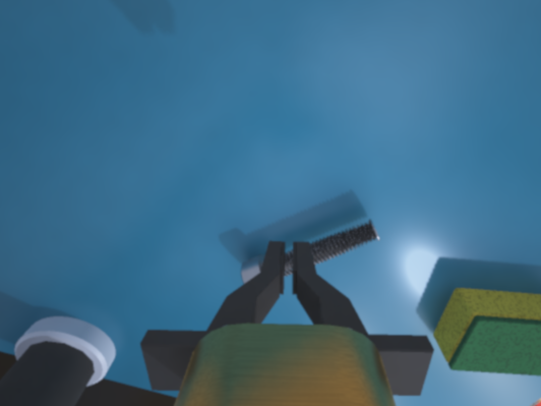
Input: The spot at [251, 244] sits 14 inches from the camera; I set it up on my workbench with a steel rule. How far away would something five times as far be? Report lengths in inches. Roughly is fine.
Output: 70 inches
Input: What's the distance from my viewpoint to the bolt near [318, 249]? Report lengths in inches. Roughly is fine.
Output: 13 inches
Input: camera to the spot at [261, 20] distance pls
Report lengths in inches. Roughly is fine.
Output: 10 inches
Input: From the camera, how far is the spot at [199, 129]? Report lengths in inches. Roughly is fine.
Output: 12 inches
